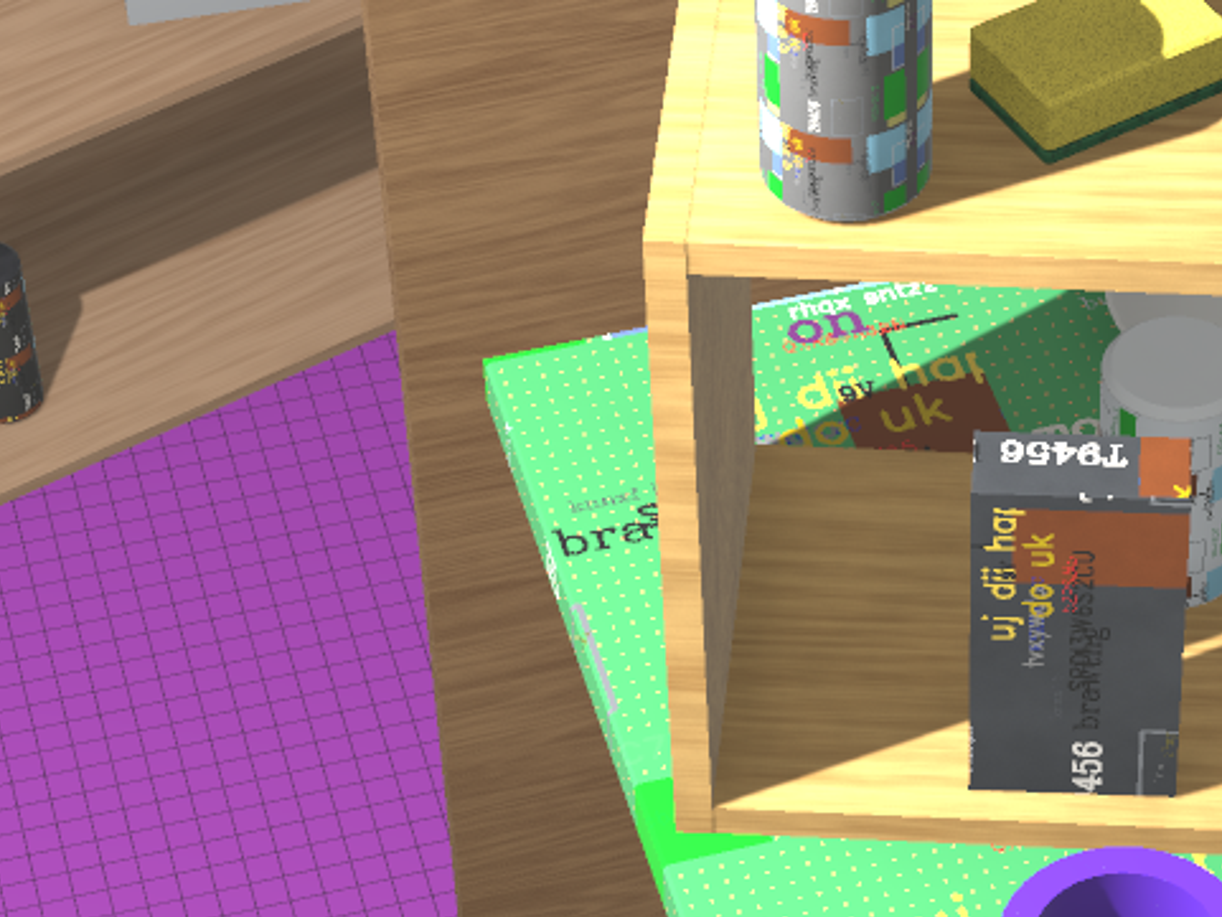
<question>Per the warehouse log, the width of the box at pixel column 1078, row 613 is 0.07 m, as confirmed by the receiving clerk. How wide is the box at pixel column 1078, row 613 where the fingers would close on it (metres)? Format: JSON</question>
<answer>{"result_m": 0.07}</answer>
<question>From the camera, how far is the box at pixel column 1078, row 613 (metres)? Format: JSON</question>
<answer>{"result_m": 1.61}</answer>
